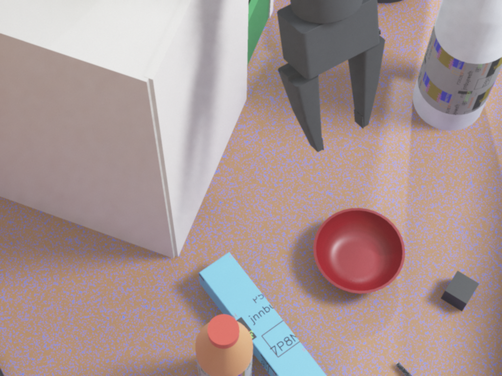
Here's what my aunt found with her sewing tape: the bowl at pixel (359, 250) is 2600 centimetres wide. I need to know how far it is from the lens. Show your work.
2600 centimetres can't be right, so I'll go by the picture.
Actual size ≈ 10.2 cm
Edges: (327, 218), (391, 282)
Size in the image = √((391 - 327)² + (282 - 218)²) = 91 px
Focal length ≈ 1020 px
Depth = focal length · actual size / size in the image = 1020 · 10.2 / 91 = 114.3 cm
